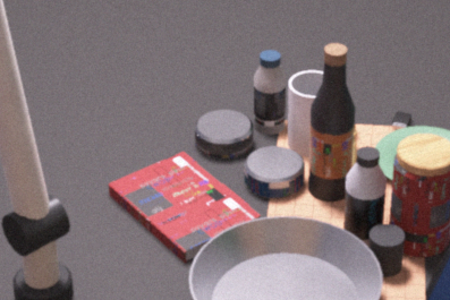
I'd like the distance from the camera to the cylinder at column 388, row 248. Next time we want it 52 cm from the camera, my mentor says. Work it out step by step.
True size ≈ 6.7 cm
Opposite edges: (386, 224), (386, 276)
Size in the image = 276 − 224 = 52 px
Focal length ≈ 1330 px
Distance = focal length × true size ÷ size in the image = 1330 × 6.7 ÷ 52 = 171.4 cm
